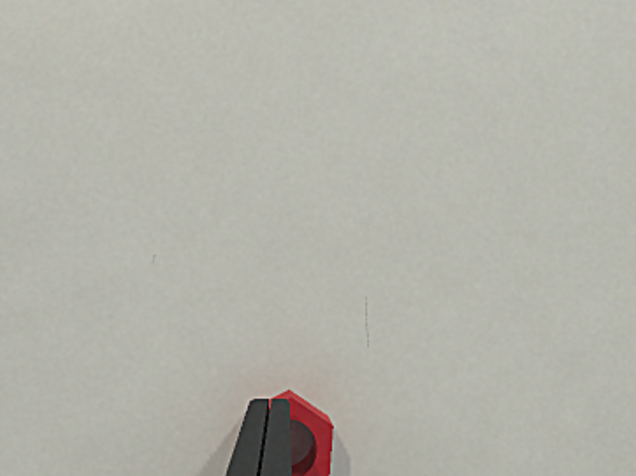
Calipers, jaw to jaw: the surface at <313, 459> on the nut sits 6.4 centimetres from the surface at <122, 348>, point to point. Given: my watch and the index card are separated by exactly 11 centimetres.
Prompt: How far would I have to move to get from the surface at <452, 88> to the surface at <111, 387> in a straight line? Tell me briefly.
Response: 14.1 centimetres

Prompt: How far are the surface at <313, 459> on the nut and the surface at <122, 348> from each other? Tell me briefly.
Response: Straight line: 6.4 centimetres.

